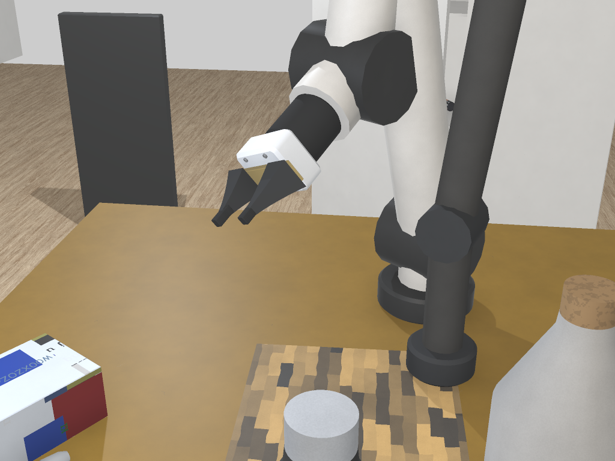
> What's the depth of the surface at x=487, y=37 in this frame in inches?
Around 26.5 in.
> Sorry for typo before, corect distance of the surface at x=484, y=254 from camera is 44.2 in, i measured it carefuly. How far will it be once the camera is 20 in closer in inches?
24.2 in.
